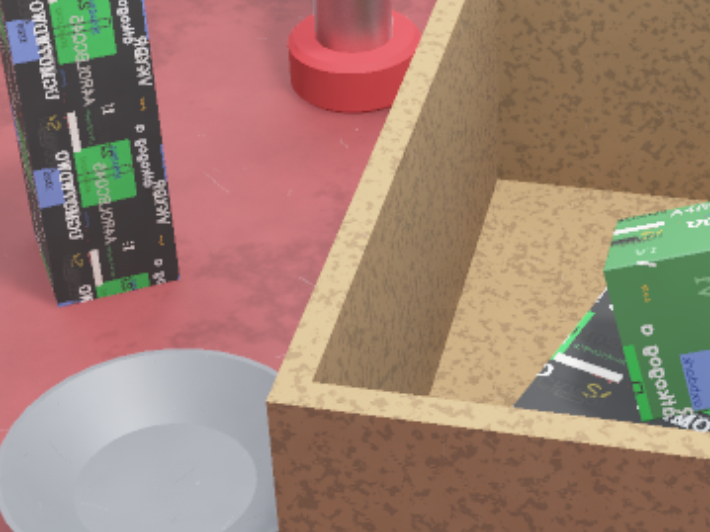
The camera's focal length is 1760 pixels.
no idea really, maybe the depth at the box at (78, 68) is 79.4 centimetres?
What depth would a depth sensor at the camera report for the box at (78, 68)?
85.6 centimetres.
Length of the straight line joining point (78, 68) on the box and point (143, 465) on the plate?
19.4 centimetres.
